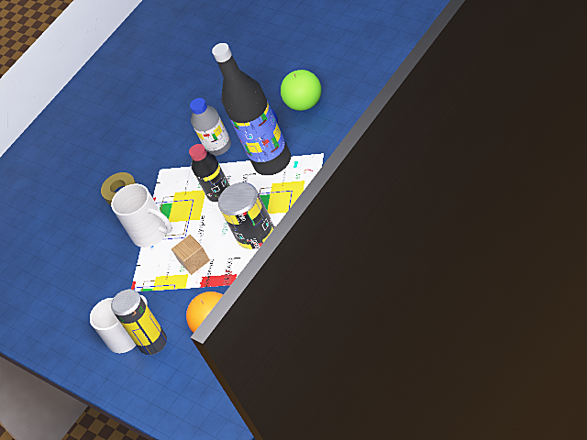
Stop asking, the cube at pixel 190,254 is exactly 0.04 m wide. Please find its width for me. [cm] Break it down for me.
Real span = 4.0 cm (as stated)
So the width is 4.0 cm.
